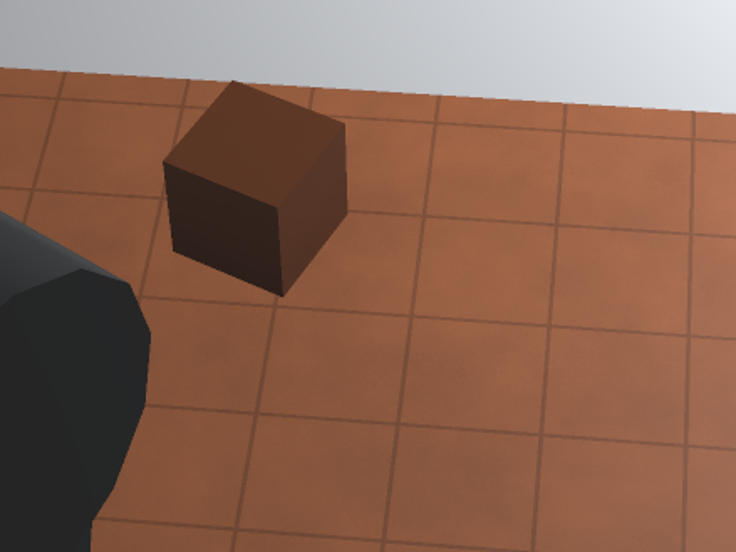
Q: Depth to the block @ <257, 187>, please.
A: 0.84 m
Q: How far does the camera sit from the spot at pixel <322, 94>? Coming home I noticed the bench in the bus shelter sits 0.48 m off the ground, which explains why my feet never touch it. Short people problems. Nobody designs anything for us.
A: 0.94 m
